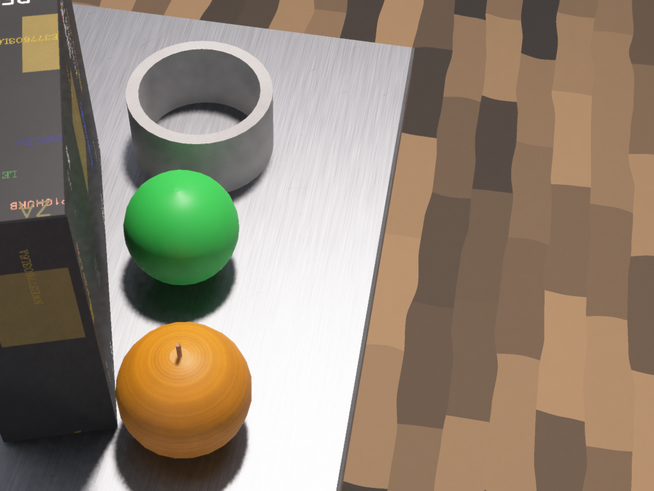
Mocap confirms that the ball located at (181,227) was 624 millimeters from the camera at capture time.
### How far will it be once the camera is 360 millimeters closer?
Going by the figure you gave, it's 264 millimeters.

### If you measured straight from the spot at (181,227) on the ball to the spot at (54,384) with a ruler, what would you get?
113 millimeters

